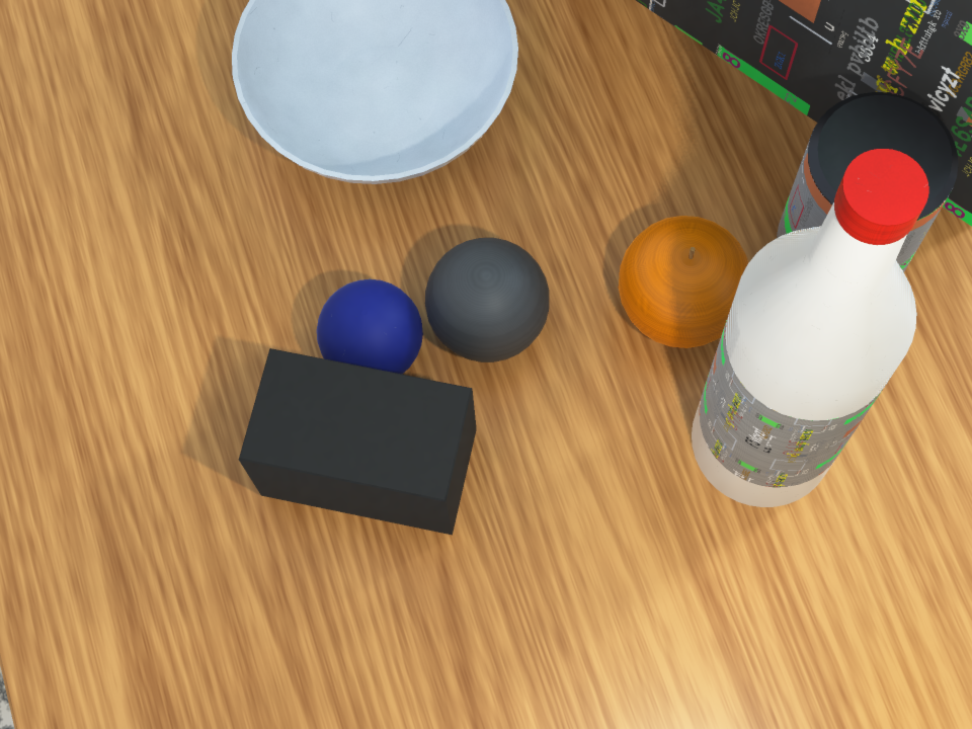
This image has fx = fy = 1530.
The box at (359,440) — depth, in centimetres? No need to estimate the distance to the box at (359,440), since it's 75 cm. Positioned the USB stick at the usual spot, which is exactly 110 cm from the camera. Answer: 75 cm
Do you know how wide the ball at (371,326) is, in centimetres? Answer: about 5.5 cm
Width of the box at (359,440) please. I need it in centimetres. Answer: about 11.3 cm
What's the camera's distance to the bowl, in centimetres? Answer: about 89.4 cm
